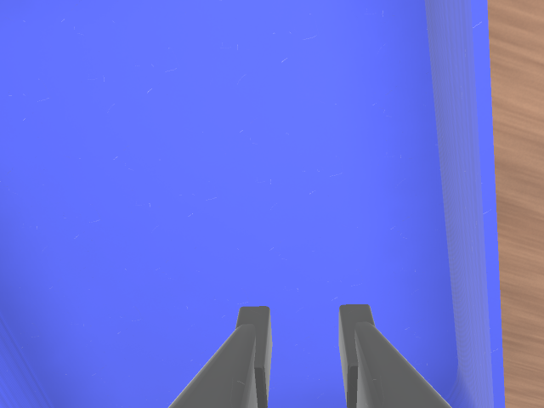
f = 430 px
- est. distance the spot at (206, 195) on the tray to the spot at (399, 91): 8.8cm.
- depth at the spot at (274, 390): 21.8cm.
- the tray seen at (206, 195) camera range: 18.1cm.
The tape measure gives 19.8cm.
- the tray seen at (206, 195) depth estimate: 19.8cm.
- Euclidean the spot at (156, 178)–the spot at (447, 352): 17.1cm.
